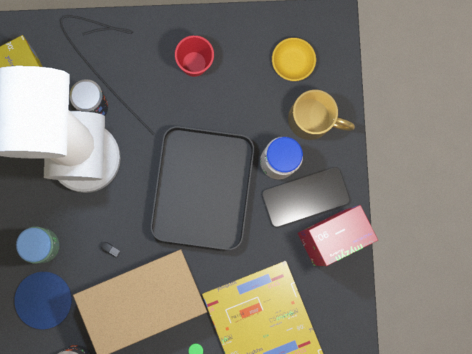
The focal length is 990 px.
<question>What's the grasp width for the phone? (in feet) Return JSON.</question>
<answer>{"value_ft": 0.2}</answer>
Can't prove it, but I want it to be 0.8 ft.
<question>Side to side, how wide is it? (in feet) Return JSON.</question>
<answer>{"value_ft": 0.2}</answer>
